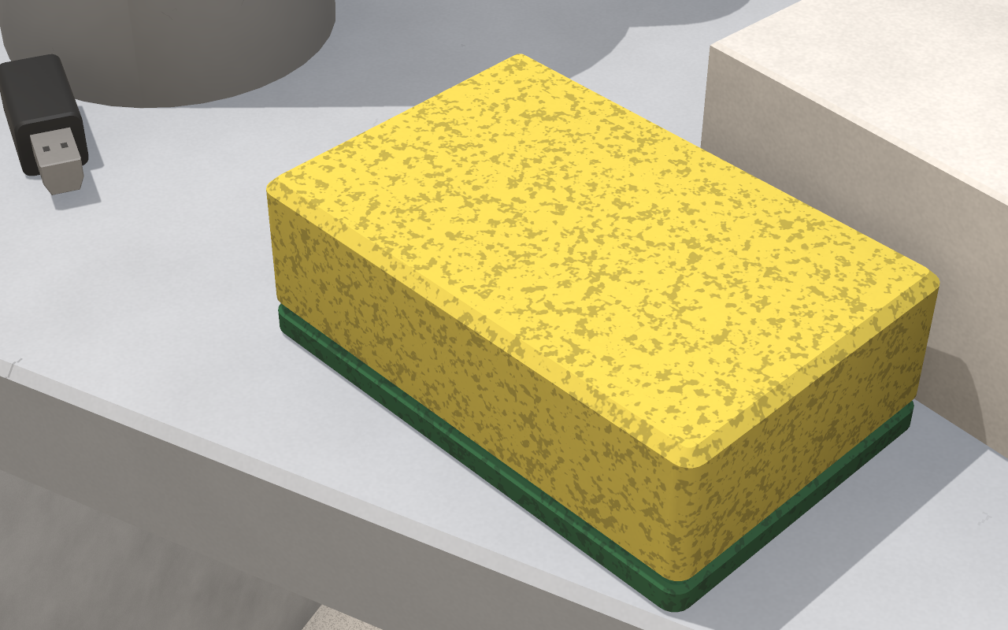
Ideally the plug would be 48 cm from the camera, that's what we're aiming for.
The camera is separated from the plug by 34.8 cm.
